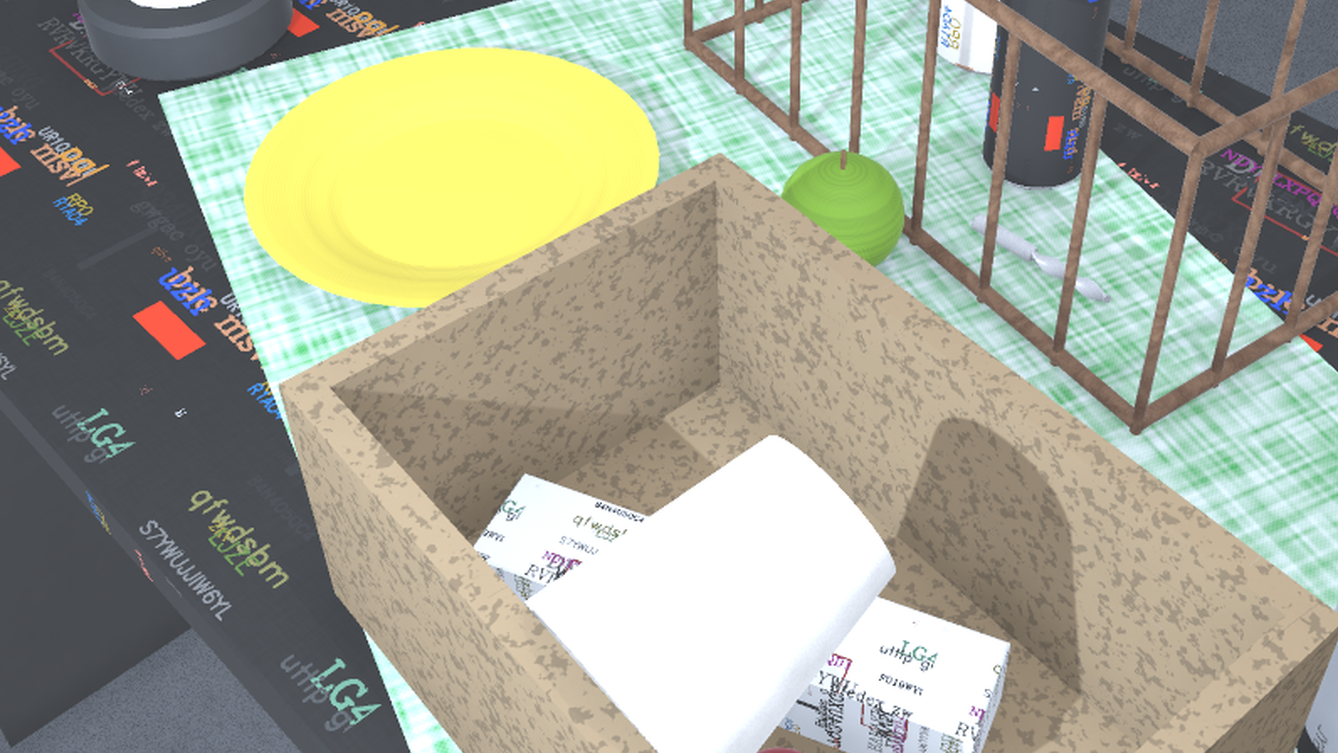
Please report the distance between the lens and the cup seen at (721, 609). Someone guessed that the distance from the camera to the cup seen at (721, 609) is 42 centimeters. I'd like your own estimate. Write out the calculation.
Physical size ~ 9.0 cm
Edge pixels: (616, 707), (848, 499)
Size in pixels = sqrt((848 - 616)**2 + (707 - 499)**2) = 312 px
Focal length ~ 1640 px
Distance = focal length * physical size / size in pixels = 1640 * 9.0 / 312 = 47.3 cm
